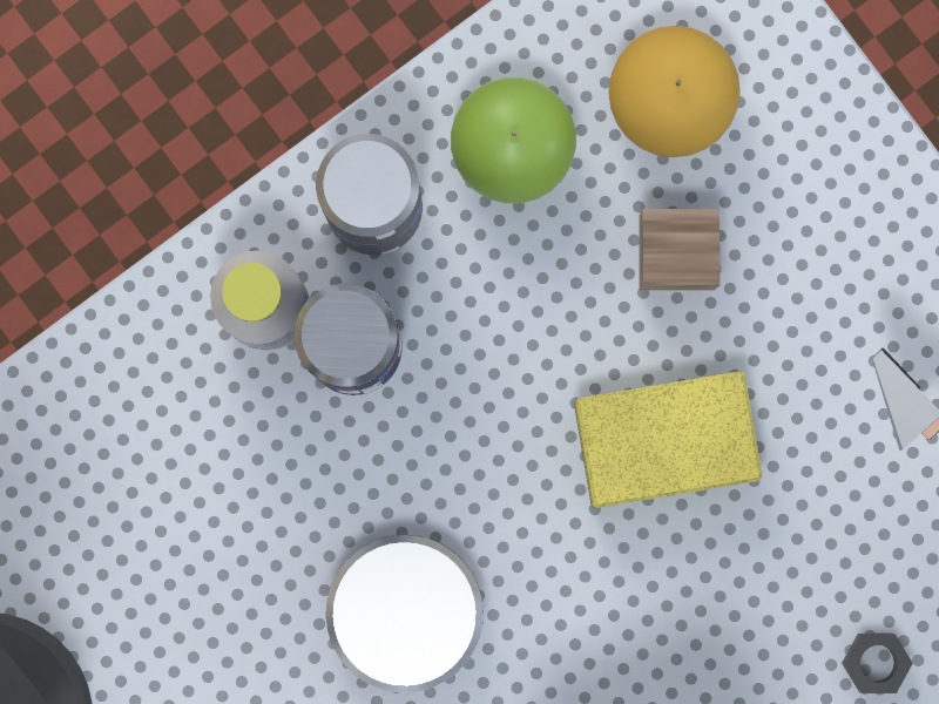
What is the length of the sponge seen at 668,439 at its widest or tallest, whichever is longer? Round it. The span of the sponge seen at 668,439 along its longest direction is 0.1 m.
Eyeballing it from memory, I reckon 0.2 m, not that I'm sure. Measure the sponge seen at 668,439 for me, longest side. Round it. The longest visible dimension of the sponge seen at 668,439 is 0.1 m.
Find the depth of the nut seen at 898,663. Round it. The distance between the lens and the nut seen at 898,663 is 1.8 m.
